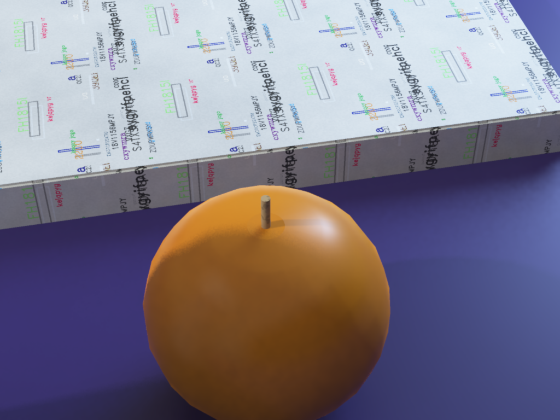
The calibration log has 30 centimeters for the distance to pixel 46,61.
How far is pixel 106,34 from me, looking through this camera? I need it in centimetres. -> 31cm
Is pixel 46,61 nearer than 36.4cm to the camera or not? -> yes
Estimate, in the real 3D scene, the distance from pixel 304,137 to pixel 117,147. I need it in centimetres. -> 4.9cm
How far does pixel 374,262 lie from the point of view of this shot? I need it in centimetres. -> 21.3cm
